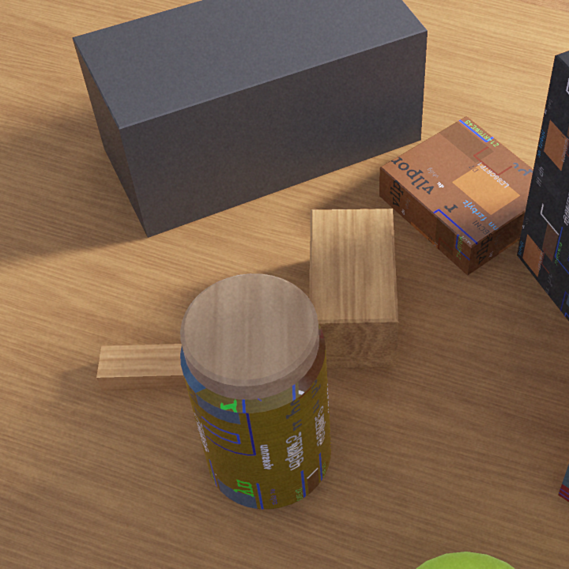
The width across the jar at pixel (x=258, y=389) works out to 6.2 cm.
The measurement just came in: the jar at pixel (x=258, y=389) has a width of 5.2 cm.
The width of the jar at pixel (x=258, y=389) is 5.2 cm.
